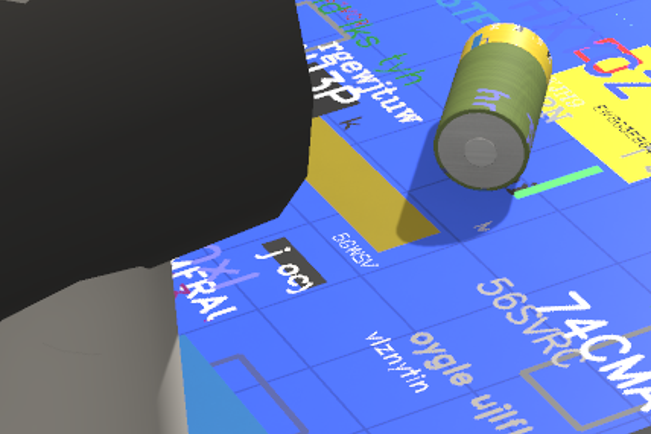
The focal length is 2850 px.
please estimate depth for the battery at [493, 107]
Around 0.966m
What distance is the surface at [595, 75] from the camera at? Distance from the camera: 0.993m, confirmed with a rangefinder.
0.993m
